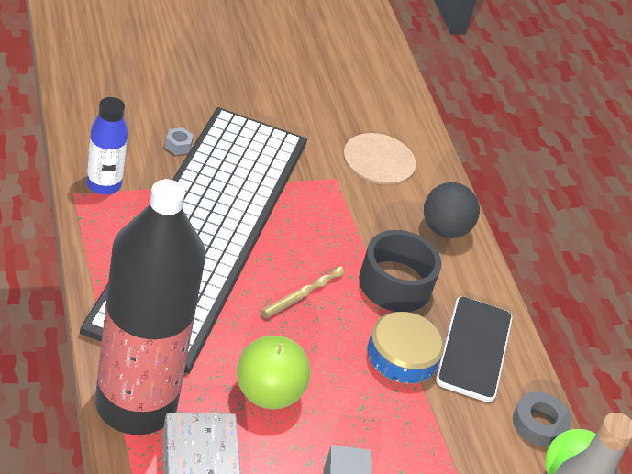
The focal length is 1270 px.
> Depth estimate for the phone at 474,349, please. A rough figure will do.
About 1.5 m.
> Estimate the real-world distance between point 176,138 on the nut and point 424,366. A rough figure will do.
About 0.5 m.
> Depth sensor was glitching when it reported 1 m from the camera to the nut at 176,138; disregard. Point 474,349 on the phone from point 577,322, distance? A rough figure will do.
About 1.2 m.
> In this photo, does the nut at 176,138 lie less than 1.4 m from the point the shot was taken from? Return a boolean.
False
